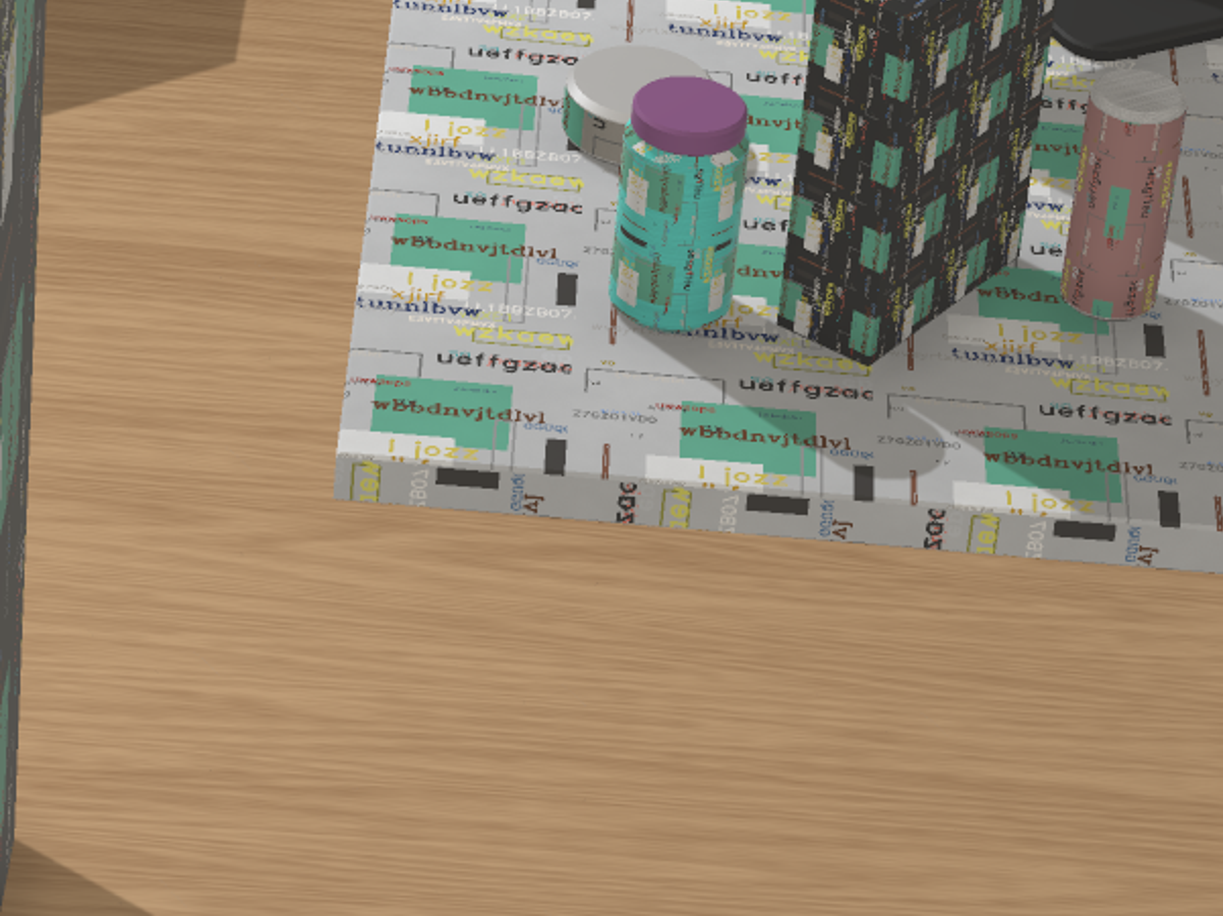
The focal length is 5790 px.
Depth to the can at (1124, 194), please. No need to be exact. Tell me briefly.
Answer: 3.1 m, roughly.
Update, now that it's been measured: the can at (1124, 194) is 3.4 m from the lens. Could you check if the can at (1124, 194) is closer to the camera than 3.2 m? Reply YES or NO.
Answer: NO
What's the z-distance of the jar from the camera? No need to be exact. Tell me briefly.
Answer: That's 3.3 m.
